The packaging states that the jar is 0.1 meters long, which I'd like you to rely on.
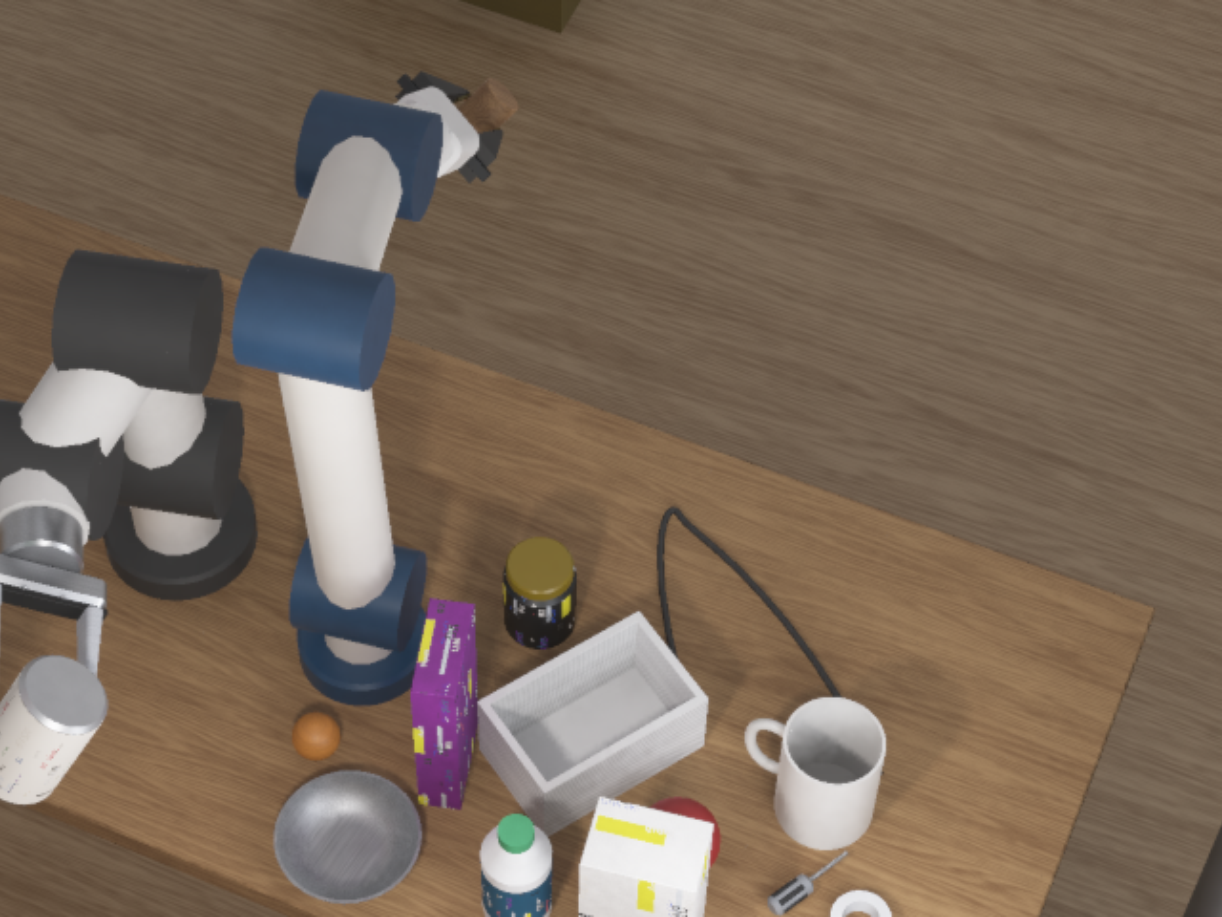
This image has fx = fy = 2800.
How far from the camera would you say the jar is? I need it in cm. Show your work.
Real size ≈ 10.0 cm (given)
Opposite edges: (539, 537), (539, 648)
Apparent size = 648 − 537 = 111 px
Depth = focal length × real size ÷ apparent size = 2800 × 10.0 ÷ 111 = 252.3 cm
